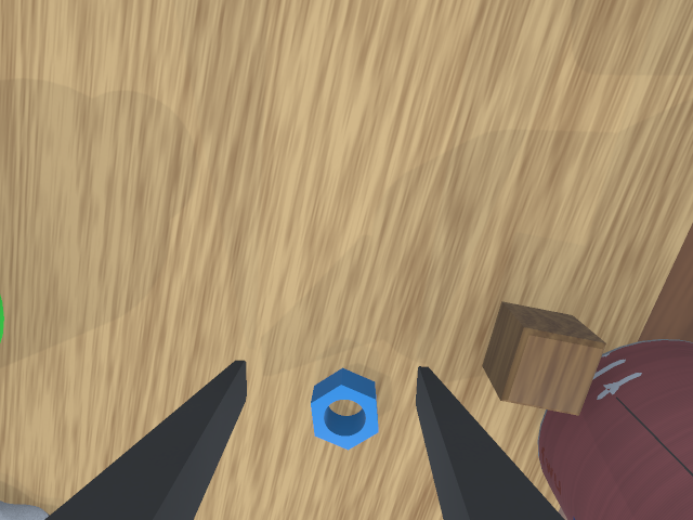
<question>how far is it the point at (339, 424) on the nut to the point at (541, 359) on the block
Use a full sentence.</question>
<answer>Going straight from the point at (339, 424) on the nut to the point at (541, 359) on the block covers 6.3 centimetres.</answer>
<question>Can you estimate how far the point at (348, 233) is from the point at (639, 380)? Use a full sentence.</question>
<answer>A string stretched from the point at (639, 380) to the point at (348, 233) would measure 8.5 centimetres.</answer>
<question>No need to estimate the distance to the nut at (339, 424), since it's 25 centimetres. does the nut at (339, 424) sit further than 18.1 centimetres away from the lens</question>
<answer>yep</answer>
